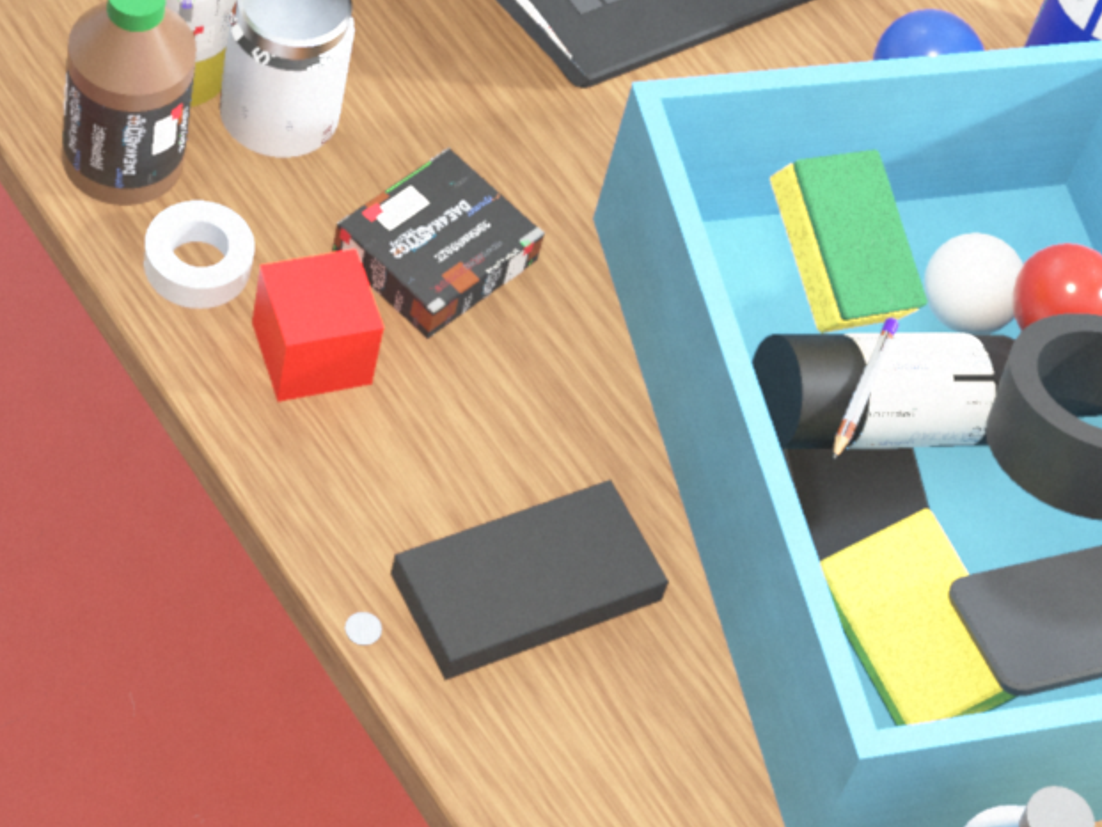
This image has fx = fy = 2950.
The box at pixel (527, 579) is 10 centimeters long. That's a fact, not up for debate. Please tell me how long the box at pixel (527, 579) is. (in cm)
10 centimeters.
